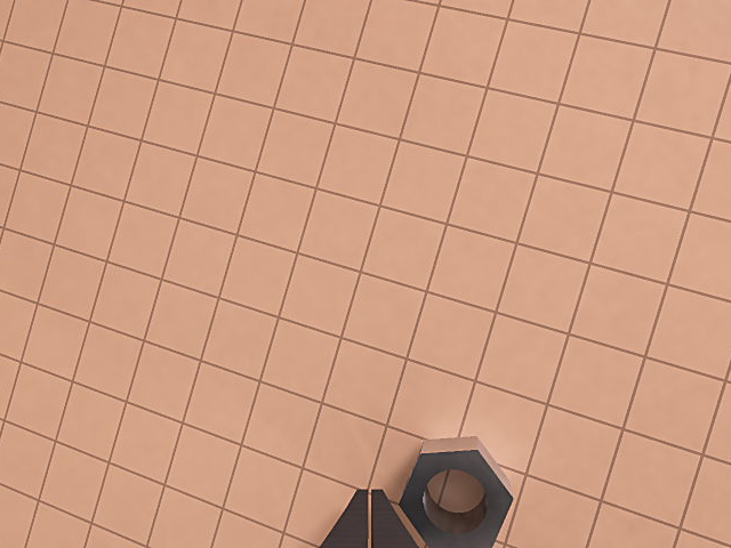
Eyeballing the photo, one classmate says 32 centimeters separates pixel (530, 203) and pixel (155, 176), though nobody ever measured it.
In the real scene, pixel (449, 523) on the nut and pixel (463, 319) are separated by 6 centimeters, point to point.
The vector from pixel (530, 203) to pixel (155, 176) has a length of 12 centimeters.
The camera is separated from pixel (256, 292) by 16 centimeters.
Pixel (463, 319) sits 15 centimeters from the camera.
